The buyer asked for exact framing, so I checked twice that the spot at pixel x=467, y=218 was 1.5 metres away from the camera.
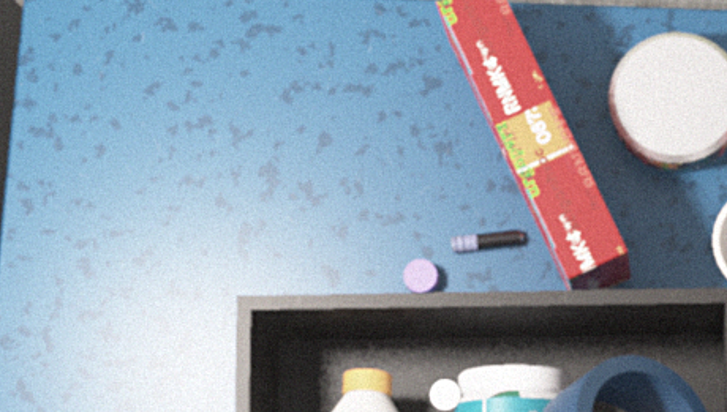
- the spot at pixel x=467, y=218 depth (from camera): 1.5 metres.
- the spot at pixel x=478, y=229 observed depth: 1.5 metres.
